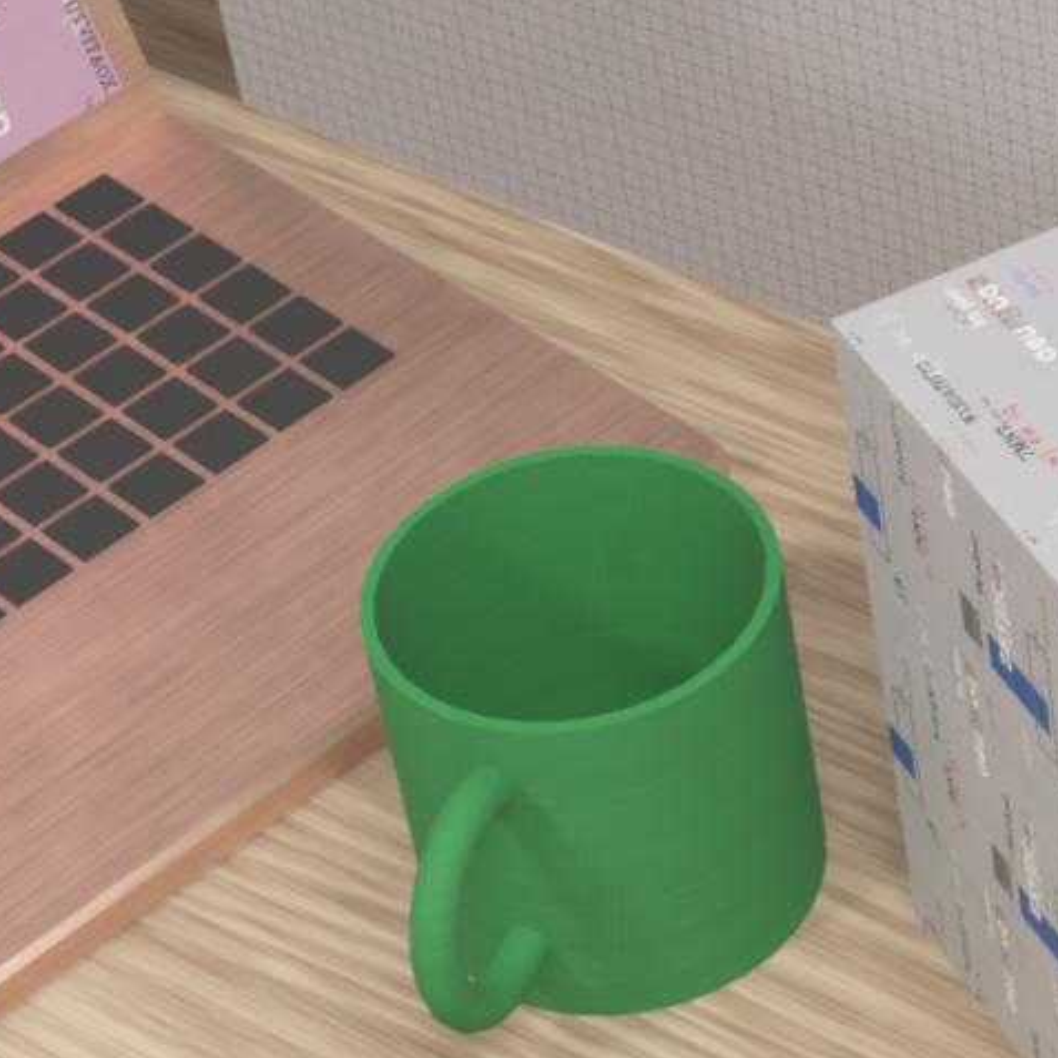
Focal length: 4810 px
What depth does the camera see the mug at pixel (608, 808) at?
Maybe 93.7cm.
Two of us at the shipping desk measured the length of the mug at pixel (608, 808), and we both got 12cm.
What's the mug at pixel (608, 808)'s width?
8.5cm wide.
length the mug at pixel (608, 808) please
12cm.
